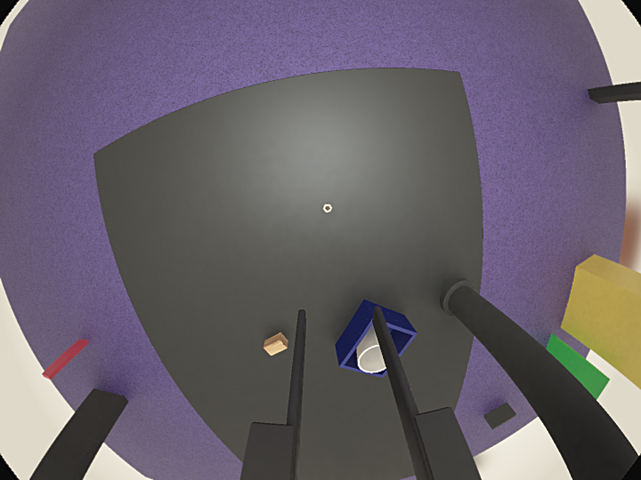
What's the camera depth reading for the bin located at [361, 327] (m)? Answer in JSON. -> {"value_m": 0.415}
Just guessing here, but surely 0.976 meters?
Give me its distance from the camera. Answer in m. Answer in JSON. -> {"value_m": 0.415}
